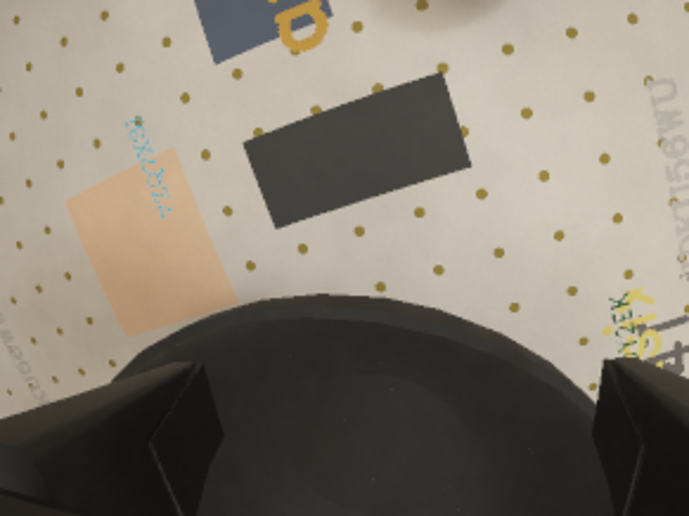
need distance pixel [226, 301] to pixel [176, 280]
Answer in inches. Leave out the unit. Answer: 0.8
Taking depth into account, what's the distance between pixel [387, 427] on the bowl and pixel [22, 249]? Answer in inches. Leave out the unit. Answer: 6.6
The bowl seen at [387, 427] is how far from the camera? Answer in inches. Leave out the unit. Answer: 7.6
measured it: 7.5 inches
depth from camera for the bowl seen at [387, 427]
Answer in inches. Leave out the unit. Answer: 7.5
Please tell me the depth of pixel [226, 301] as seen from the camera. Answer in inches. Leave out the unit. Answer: 7.4
